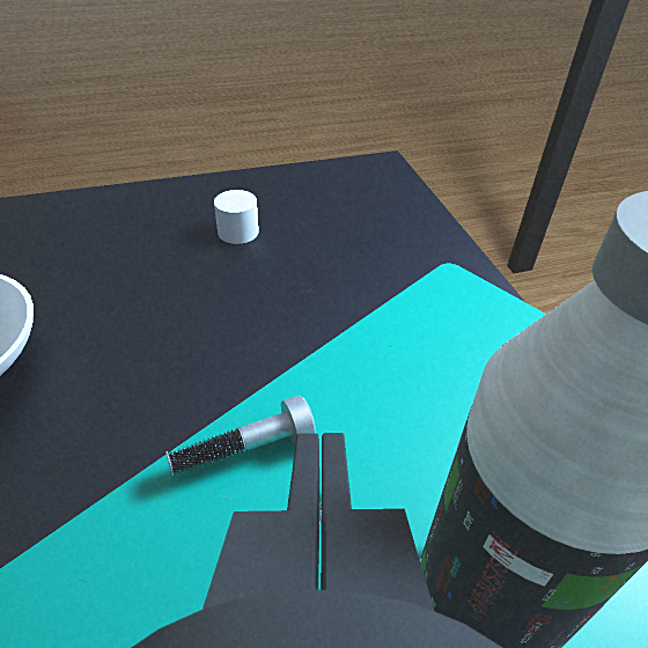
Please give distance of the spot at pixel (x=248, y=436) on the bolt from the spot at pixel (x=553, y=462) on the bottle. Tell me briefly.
Roughly 16 centimeters.
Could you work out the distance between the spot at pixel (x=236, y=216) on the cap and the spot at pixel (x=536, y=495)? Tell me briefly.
~29.4 centimeters
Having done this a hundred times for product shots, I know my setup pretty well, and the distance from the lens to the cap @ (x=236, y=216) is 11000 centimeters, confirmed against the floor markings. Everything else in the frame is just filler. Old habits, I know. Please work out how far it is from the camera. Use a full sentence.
About 37.7 centimeters, going by the photo. Is 11000 centimeters a typo?
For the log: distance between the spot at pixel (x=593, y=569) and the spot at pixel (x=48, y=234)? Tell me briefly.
Straight line: 38.7 centimeters.
